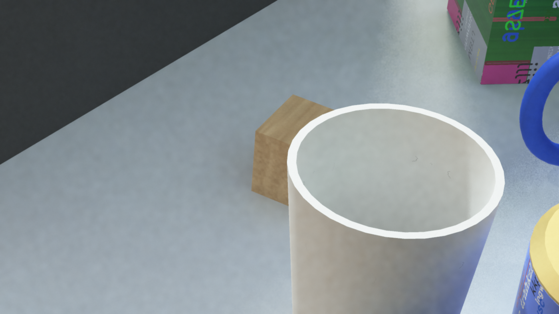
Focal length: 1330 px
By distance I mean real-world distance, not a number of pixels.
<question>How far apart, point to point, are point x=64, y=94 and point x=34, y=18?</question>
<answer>5.2 cm.</answer>
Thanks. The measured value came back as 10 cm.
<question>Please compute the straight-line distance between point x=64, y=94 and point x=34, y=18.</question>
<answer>10 cm.</answer>
